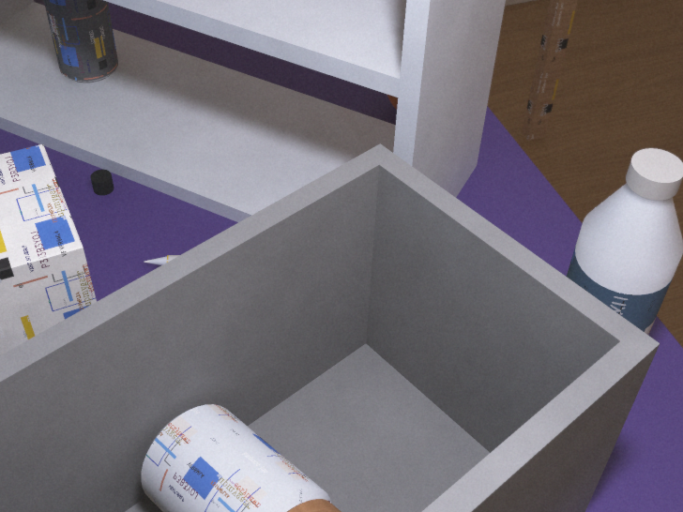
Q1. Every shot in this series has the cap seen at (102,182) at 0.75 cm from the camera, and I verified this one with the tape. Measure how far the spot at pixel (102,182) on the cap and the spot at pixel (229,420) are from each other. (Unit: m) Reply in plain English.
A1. Somewhere around 0.296m.

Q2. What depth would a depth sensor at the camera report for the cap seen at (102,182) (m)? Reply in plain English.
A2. About 0.747m, going by the photo. Is 0.75 cm a typo?

